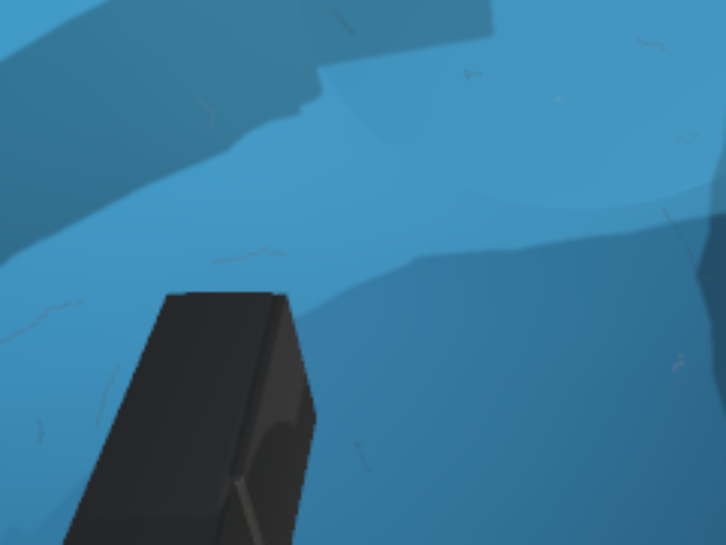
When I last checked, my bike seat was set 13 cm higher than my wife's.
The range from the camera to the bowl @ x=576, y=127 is 19 cm.
